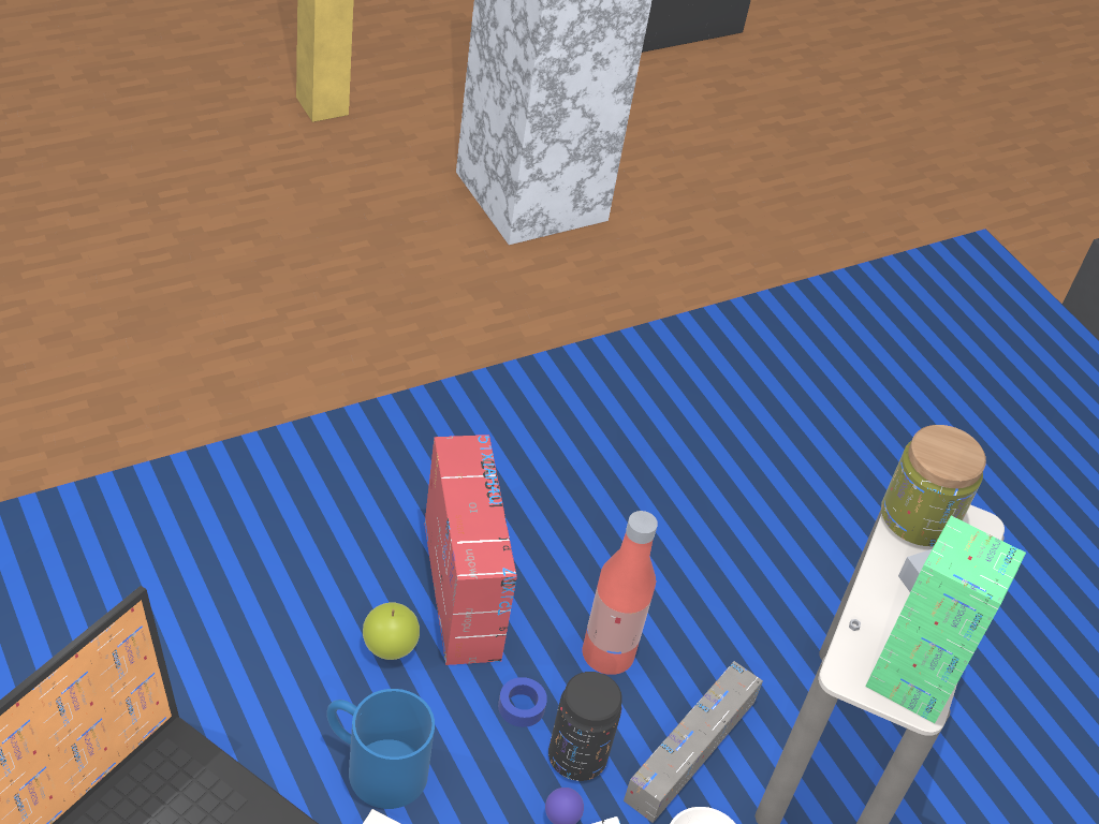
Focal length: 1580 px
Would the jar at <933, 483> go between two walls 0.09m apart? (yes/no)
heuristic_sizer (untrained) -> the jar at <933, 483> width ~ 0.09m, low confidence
Yes.
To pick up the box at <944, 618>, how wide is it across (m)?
Something like 0.07m.
